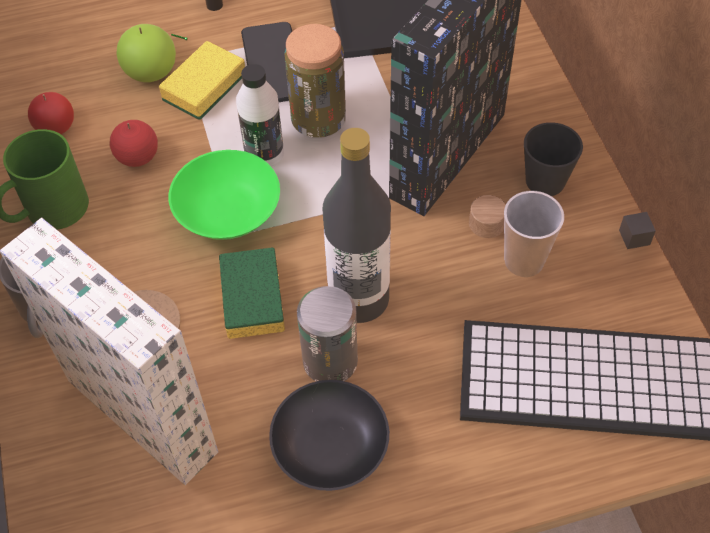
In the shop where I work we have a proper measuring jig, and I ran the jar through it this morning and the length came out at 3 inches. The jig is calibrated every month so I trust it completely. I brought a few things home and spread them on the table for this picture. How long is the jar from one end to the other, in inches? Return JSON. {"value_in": 3}
